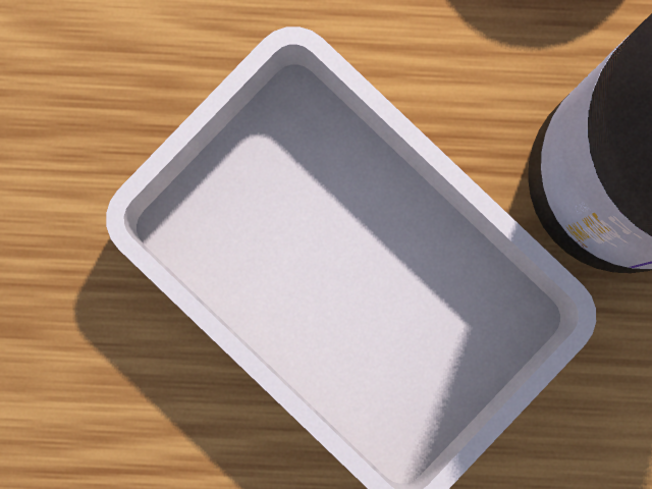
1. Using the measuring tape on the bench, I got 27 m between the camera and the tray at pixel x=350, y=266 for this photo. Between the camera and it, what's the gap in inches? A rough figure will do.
I think there's been a mix-up: it looks like 27 inches, not 27 m.
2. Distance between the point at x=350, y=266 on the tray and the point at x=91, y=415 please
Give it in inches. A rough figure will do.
5 inches
